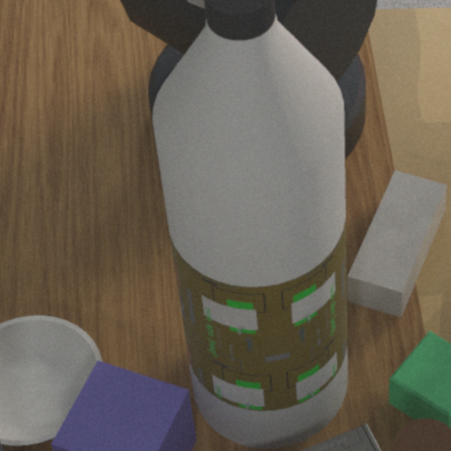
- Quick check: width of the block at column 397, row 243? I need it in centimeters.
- about 3.7 cm
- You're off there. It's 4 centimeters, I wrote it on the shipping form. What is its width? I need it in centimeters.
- 4 cm
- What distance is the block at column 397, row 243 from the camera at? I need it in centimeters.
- about 100.1 cm
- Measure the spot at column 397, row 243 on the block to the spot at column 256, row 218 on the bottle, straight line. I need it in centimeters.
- about 24.5 cm
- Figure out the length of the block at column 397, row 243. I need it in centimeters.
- about 9.3 cm
